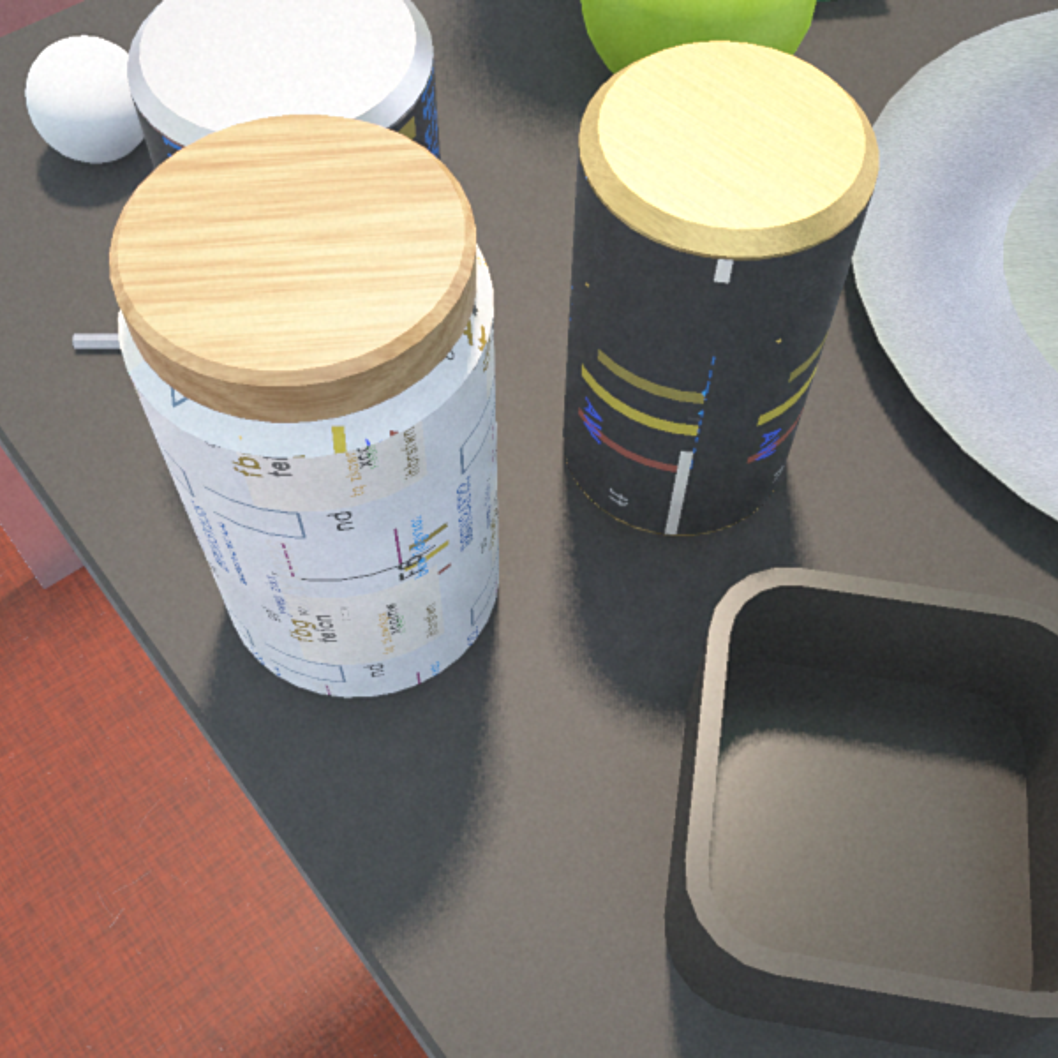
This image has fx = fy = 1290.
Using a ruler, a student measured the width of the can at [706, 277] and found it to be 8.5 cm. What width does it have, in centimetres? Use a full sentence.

The physical width of the can at [706, 277] comes out to 8.5 centimetres.

